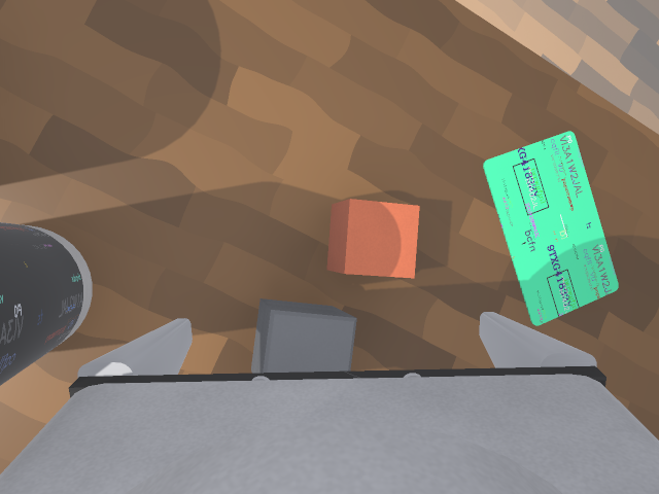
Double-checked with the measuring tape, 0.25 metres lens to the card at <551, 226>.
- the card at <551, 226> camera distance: 0.25 metres.
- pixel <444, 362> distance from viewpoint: 0.238 metres.
